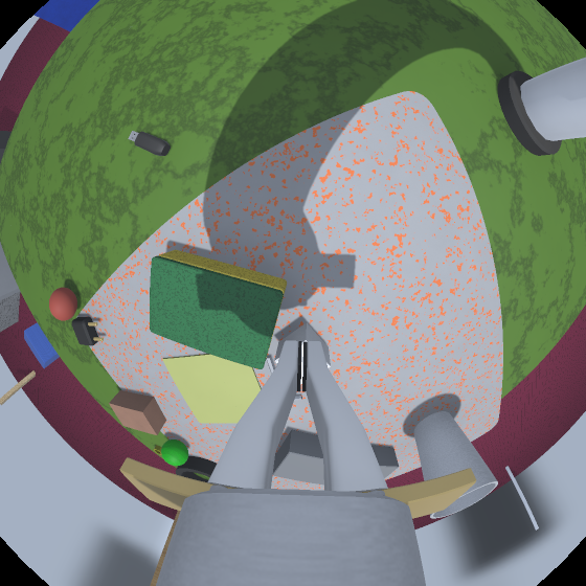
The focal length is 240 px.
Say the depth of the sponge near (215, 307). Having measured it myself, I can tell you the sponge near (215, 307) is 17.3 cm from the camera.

17.3 cm

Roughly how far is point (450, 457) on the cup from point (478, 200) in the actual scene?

26.8 cm

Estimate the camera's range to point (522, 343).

20.8 cm

